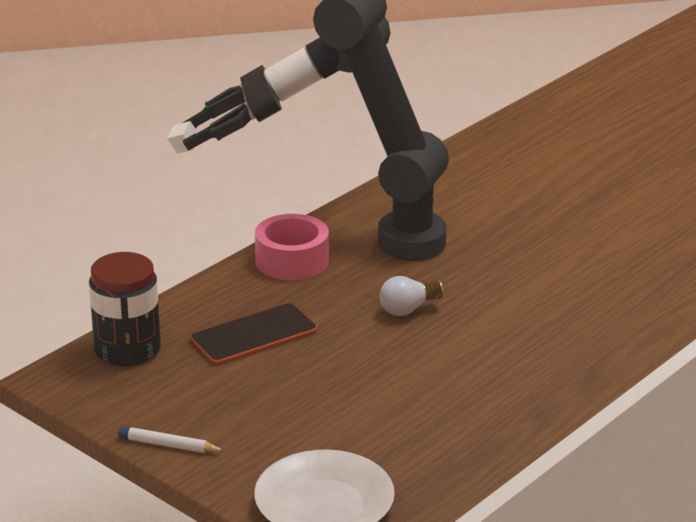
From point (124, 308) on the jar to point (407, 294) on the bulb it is 0.4 meters.
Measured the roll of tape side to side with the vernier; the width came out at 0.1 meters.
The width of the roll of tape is 0.1 meters.
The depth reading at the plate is 2.1 meters.
